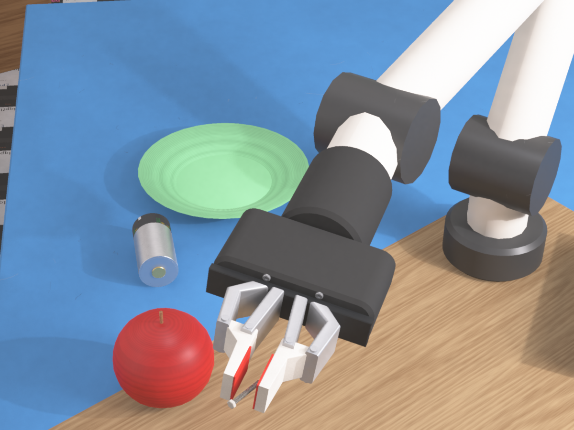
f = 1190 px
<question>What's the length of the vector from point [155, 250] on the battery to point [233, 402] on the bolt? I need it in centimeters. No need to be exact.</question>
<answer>About 34 centimetres.</answer>
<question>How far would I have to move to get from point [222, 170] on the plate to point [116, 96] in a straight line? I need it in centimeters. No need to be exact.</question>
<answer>About 18 centimetres.</answer>
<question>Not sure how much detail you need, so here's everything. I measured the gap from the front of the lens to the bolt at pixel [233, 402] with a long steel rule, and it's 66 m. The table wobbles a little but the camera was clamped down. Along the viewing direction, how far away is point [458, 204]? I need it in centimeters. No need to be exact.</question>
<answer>About 104 centimetres.</answer>
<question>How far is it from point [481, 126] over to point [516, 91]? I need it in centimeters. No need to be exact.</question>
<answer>About 4 centimetres.</answer>
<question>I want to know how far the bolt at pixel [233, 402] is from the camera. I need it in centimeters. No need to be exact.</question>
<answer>Roughly 66 centimetres. The 66 m figure must have the wrong number or unit.</answer>
